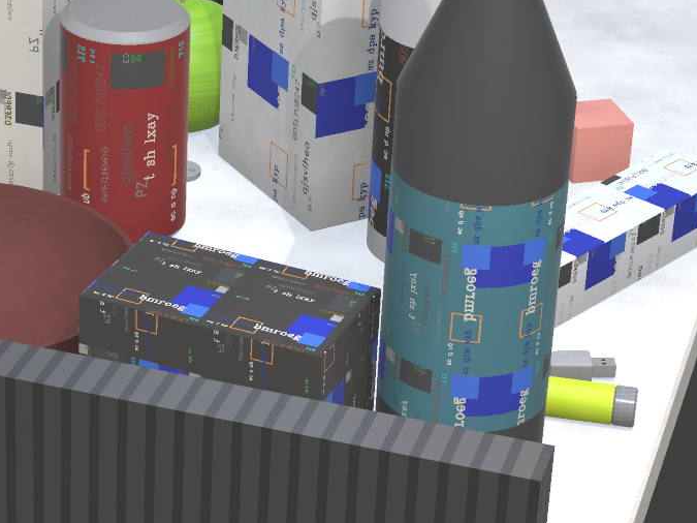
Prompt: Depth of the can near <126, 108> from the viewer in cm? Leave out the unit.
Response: 129.4

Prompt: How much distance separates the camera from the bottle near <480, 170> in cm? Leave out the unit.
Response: 106.1

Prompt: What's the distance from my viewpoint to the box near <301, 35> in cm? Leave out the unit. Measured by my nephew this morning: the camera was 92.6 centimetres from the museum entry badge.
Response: 132.9

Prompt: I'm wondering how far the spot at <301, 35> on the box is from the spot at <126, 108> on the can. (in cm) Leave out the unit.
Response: 10.1

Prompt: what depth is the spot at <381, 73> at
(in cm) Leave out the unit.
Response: 130.1

